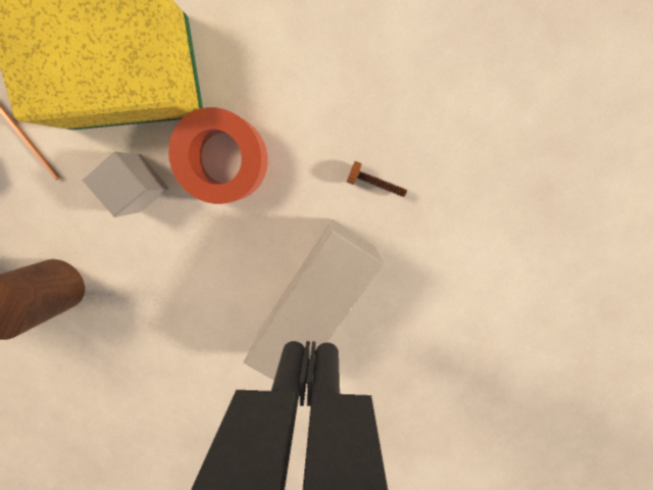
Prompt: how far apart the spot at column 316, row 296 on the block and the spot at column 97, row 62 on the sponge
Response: That's roughly 16.7 centimetres.

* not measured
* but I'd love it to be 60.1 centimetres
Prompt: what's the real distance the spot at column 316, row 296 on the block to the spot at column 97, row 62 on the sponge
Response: My estimate is 16.7 centimetres.

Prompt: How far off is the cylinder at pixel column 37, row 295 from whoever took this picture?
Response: It's about 19.2 centimetres away.

